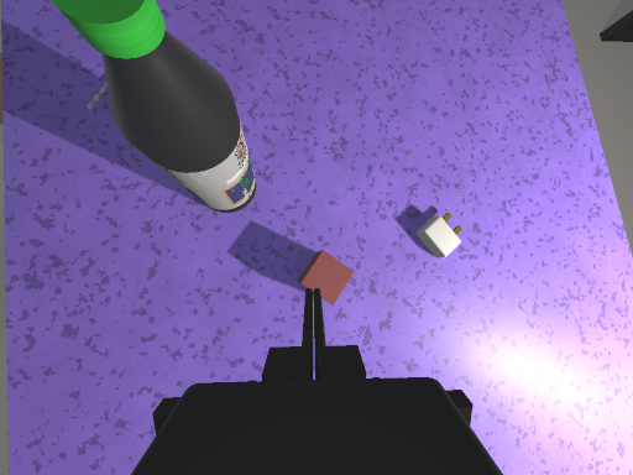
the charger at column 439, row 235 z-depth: 0.284 meters.
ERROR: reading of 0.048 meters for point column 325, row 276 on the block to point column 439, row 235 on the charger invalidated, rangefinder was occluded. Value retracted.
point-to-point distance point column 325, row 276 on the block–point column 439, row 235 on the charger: 0.156 meters.
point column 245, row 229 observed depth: 0.267 meters.
